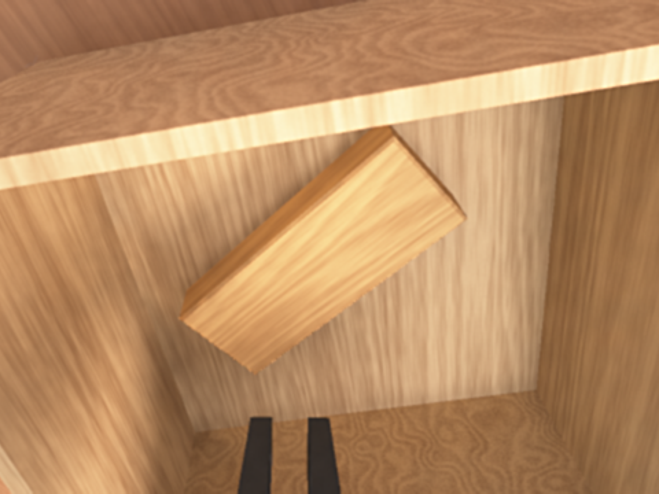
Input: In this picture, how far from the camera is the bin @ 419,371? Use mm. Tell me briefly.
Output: Looks like 199 millimetres.
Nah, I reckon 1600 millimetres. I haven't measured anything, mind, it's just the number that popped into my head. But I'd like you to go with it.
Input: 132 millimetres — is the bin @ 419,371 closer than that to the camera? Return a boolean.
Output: false
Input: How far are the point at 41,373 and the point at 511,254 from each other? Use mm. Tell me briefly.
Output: Estimated: 139 millimetres.
